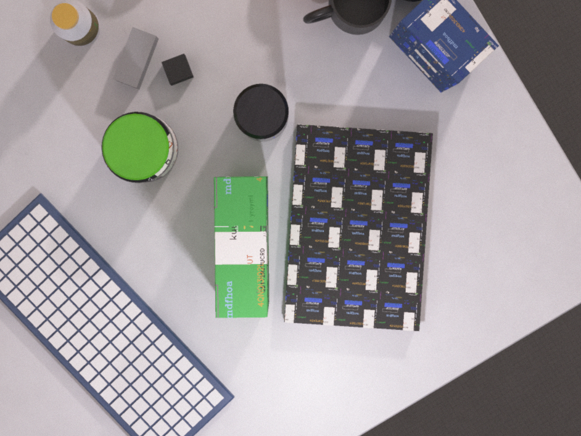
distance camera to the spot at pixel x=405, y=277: 5.5ft
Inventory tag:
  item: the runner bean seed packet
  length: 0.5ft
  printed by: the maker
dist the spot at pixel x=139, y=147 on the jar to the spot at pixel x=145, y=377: 1ft
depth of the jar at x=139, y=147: 5.2ft
